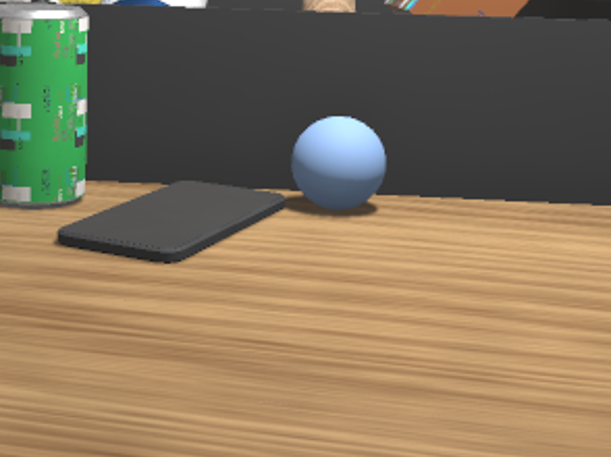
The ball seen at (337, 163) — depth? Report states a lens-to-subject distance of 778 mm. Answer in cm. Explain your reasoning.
Distance from the camera = 77.8 cm (as stated)
No estimate is needed, so the answer is 77.8 cm.
